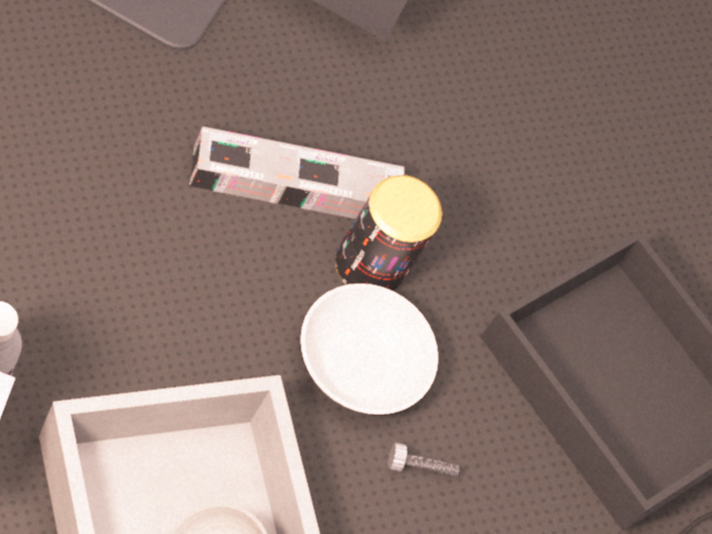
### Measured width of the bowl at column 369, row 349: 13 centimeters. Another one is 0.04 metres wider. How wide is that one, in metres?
0.17 metres

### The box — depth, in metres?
about 2.25 metres

